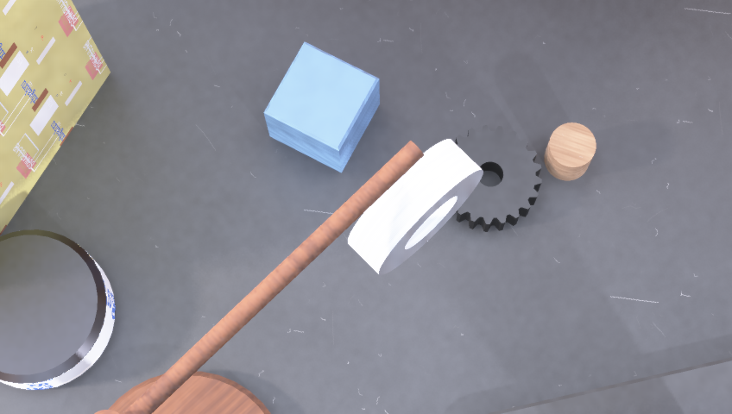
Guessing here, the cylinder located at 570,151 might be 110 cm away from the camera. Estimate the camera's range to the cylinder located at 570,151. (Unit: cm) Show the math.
Real size ≈ 2.5 cm
Edge pixels: (549, 141), (590, 161)
Size in the image = √((590 − 549)² + (161 − 141)²) = 46 px
Focal length ≈ 1460 px
Depth = focal length × real size / size in the image = 1460 × 2.5 / 46 = 79.3 cm
